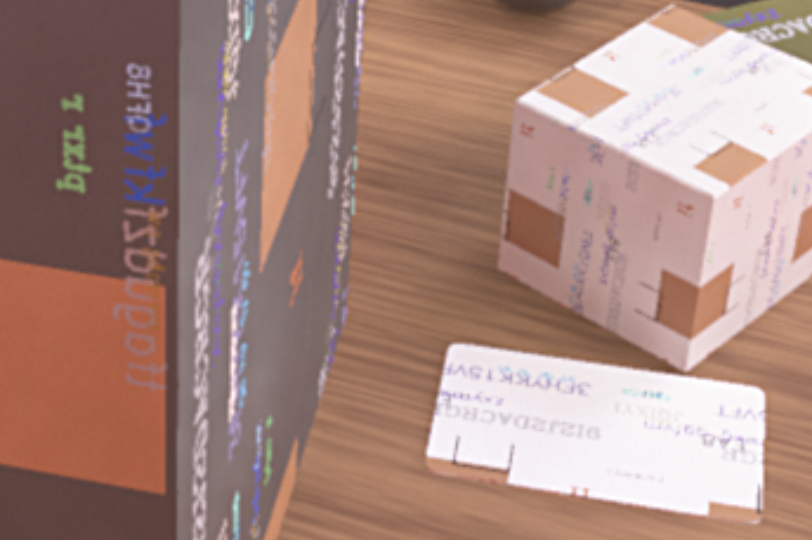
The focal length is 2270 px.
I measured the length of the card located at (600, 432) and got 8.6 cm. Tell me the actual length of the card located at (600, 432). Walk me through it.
Physical span ≈ 8.6 cm, as given
Answer: 8.6 cm
